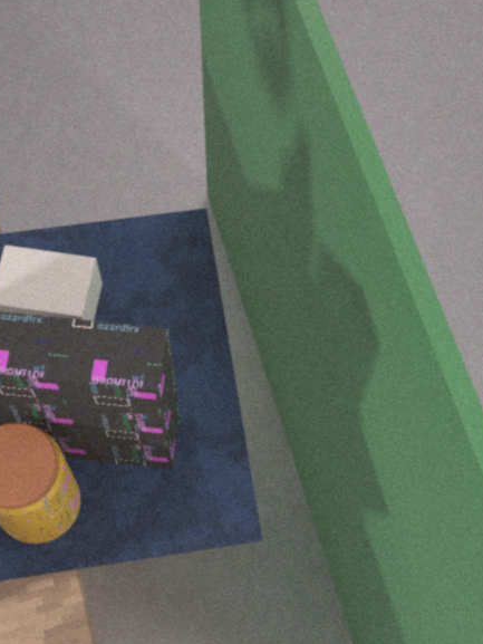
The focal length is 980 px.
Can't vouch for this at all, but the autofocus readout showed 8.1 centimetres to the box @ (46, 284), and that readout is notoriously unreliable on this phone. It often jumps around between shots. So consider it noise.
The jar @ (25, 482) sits 86.7 centimetres from the camera.
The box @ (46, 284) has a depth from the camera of 104.2 centimetres.
